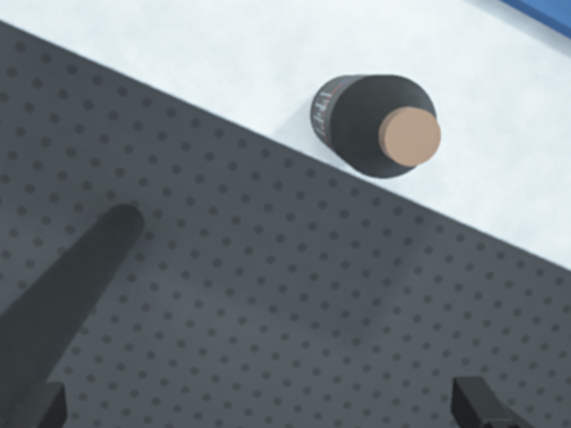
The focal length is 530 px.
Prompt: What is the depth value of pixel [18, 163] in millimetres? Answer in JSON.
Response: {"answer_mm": 1096}

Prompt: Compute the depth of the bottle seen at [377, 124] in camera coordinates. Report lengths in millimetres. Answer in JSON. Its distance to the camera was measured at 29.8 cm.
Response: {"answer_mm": 298}

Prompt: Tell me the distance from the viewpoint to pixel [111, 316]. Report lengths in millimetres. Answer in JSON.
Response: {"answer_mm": 1214}

